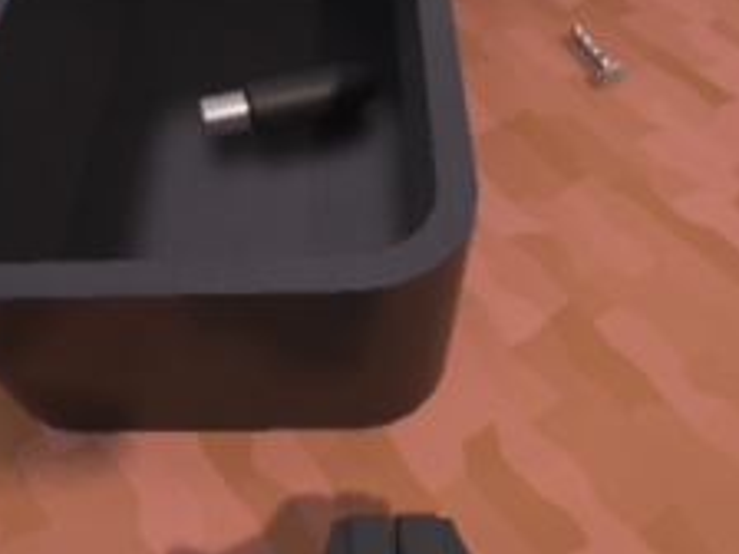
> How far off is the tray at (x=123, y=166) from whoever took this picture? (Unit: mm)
178
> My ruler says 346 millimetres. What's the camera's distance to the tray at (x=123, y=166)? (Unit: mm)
346
